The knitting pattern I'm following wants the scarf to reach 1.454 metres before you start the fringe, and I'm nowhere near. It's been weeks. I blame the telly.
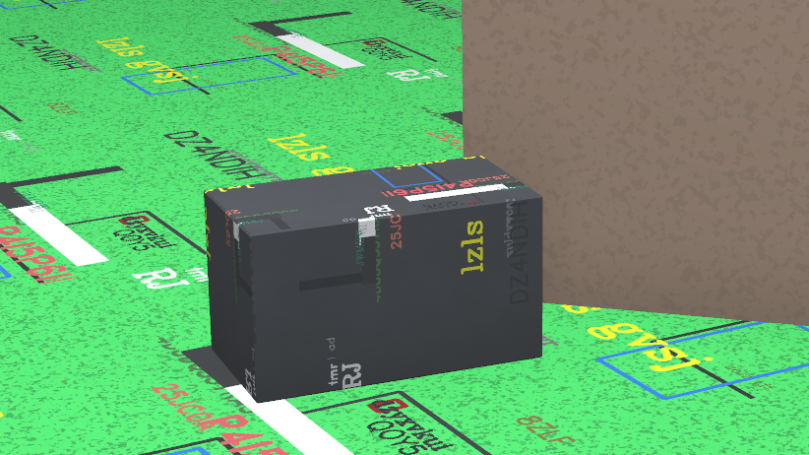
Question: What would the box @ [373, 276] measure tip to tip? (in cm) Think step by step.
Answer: Depth ≈ 91.1 cm
Edges: (208, 299), (541, 257)
Size in the image = √((541 − 208)² + (299 − 257)²) = 336 px
Focal length ≈ 2190 px
True size = depth × size in the image ÷ focal length = 91.1 × 336 ÷ 2190 = 14.0 cm
